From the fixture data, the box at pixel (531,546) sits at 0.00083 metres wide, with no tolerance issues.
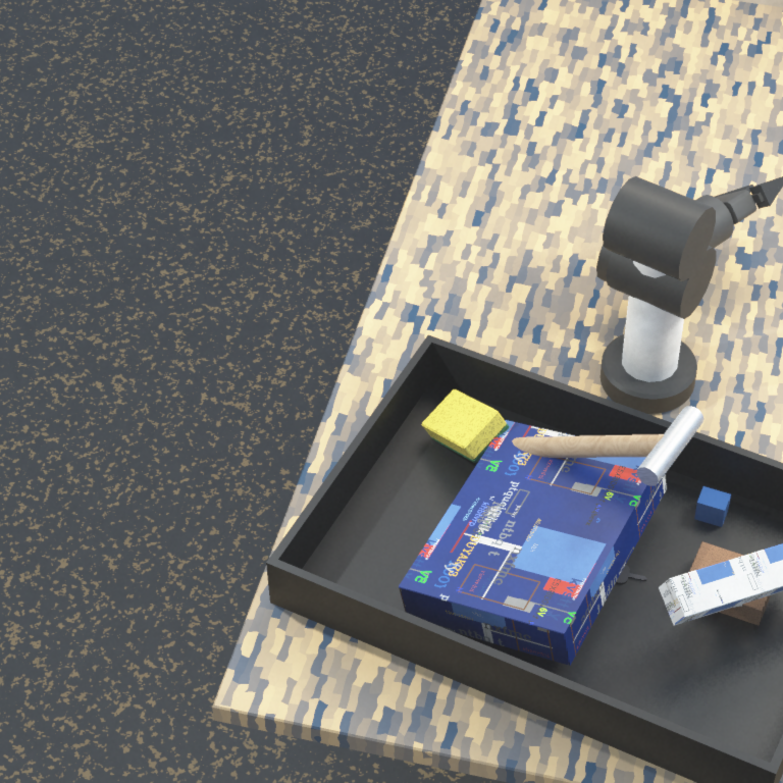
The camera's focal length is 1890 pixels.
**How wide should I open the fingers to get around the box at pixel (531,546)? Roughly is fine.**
About 0.2 metres, going by the photo. Is 0.00083 metres a typo?

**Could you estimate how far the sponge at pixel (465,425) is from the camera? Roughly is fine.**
2.3 metres

